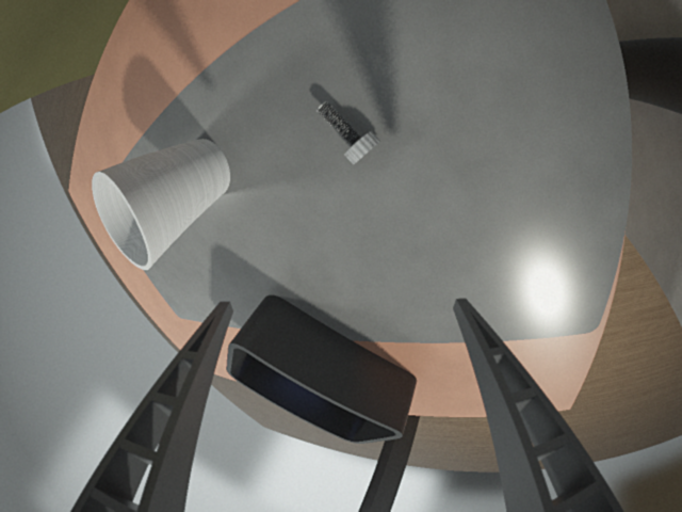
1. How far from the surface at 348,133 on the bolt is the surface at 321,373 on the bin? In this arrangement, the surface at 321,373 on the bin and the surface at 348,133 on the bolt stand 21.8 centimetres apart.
21.8 centimetres
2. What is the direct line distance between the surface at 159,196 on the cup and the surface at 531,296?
27.9 centimetres
